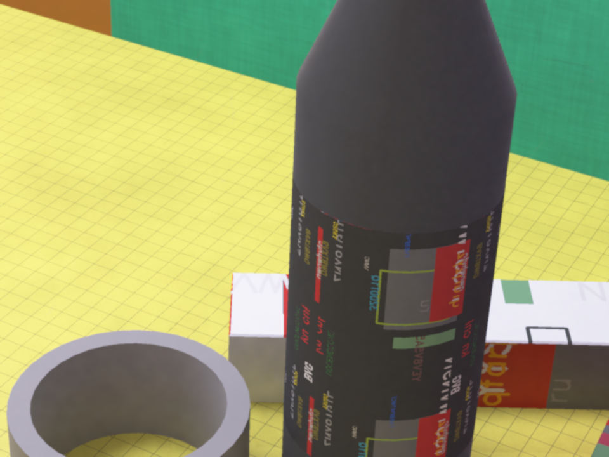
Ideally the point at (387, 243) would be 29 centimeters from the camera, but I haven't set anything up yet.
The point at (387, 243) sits 52 centimeters from the camera.
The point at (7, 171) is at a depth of 83 centimeters.
